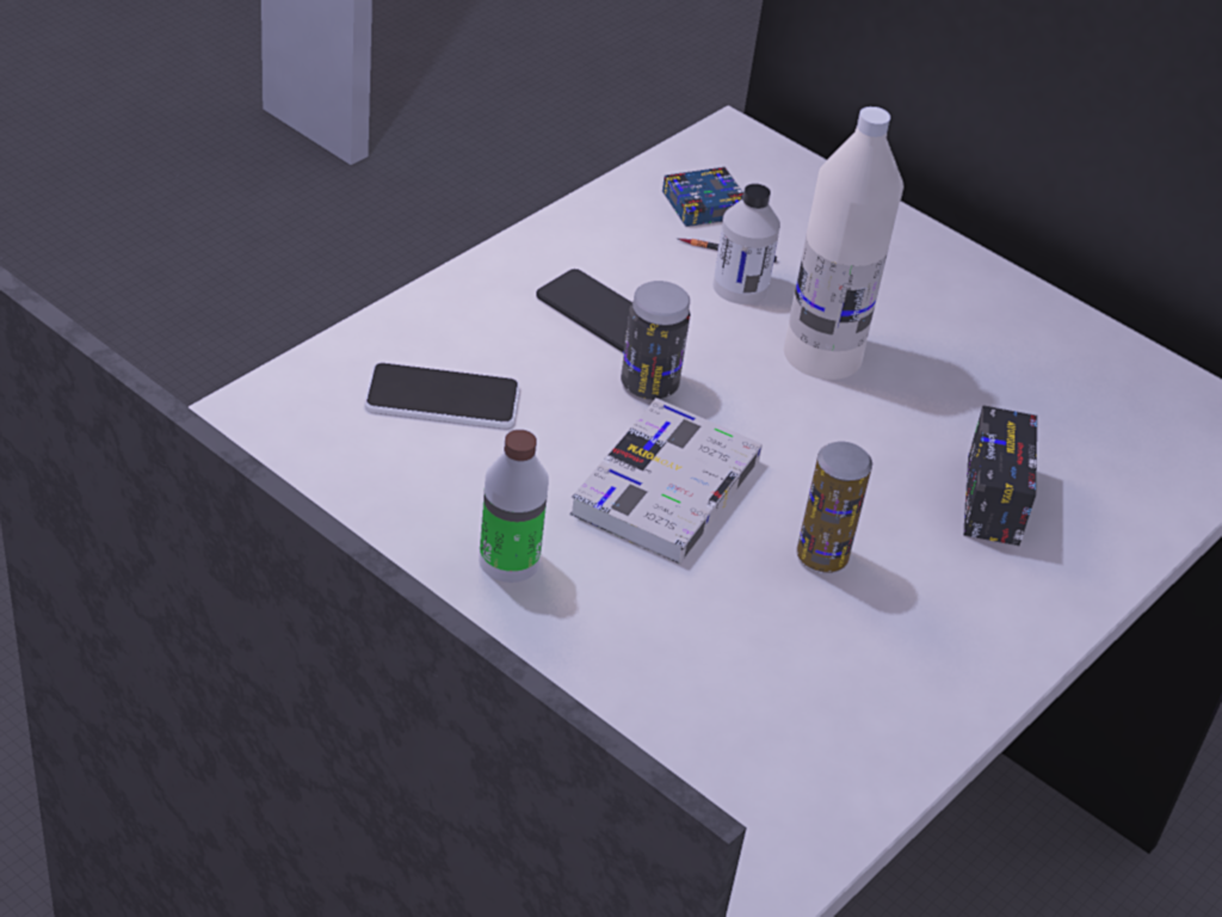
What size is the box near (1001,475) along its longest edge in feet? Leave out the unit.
0.5
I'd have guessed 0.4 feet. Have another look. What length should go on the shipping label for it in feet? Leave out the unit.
0.5
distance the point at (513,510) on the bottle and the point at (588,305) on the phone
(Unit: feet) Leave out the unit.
1.5
